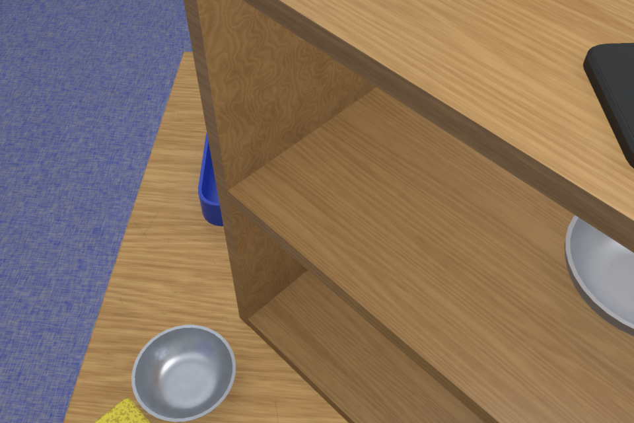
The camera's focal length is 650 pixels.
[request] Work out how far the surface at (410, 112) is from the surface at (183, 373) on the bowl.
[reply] 12.7 inches
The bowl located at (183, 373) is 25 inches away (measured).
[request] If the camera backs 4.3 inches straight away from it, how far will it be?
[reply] 29.3 inches
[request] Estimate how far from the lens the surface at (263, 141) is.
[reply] 19.6 inches
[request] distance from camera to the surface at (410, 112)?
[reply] 21.9 inches
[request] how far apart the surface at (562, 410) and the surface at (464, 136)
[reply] 8.5 inches
